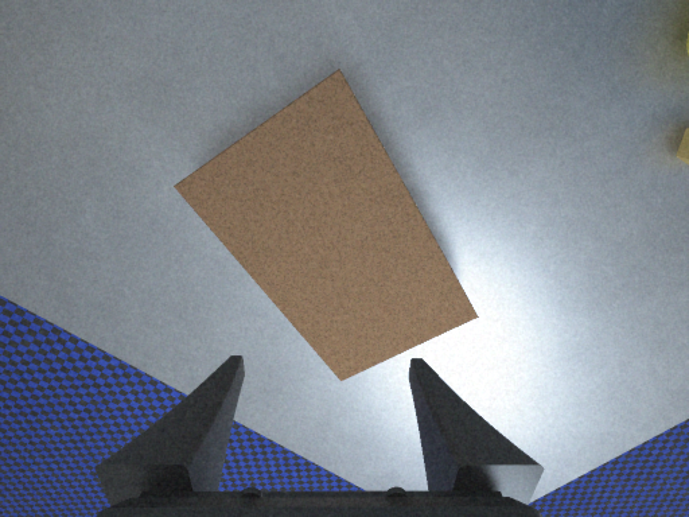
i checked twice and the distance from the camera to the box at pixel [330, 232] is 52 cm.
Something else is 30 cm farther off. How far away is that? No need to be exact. 82 cm.
